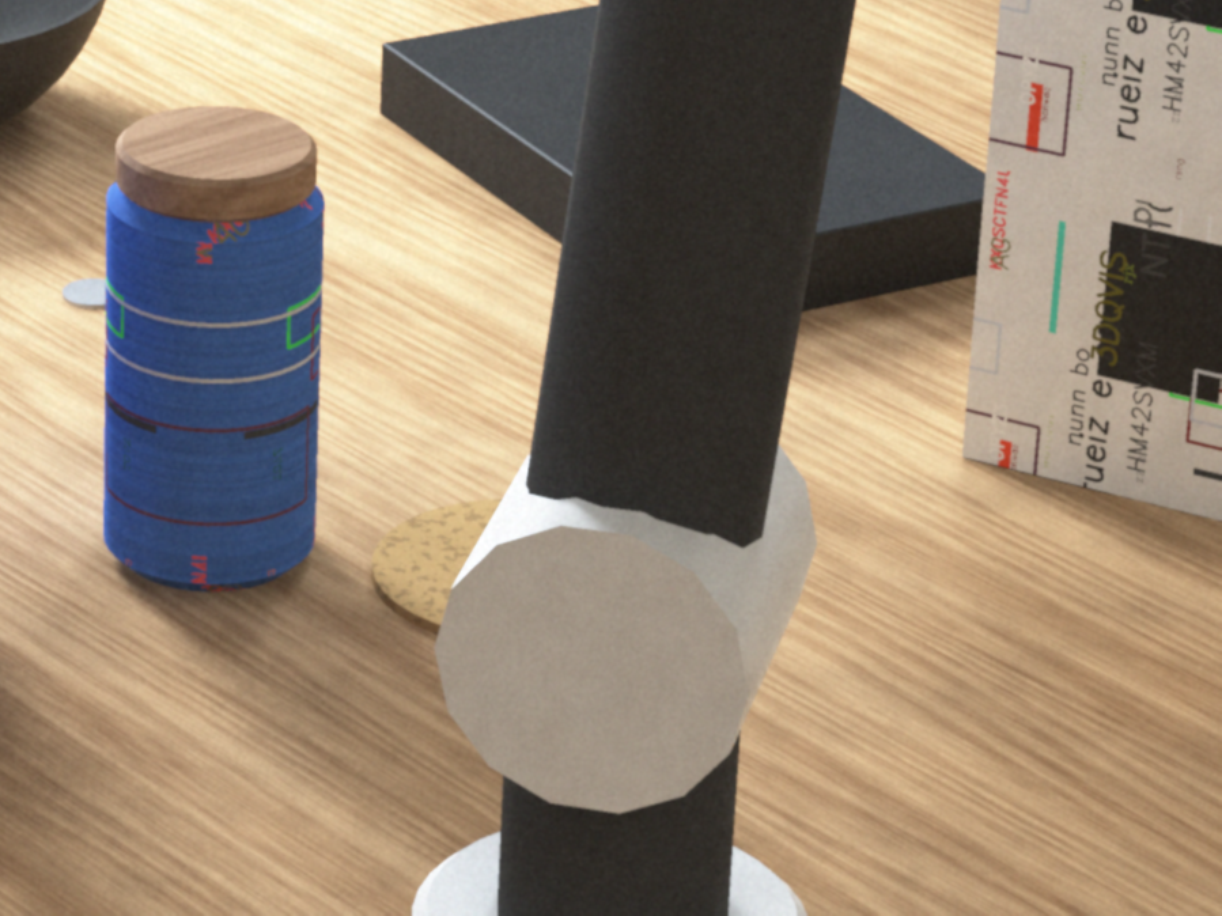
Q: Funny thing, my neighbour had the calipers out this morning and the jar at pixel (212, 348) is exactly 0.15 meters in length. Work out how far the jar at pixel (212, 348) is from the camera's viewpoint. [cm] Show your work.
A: True span = 15.0 cm (as stated)
Opposite edges: (211, 591), (216, 106)
Span in the image = sqrt((216 - 211)**2 + (591 - 106)**2) = 485 px
Focal length ~ 5480 px
Depth = focal length * true span / span in the image = 5480 * 15.0 / 485 = 169.5 cm
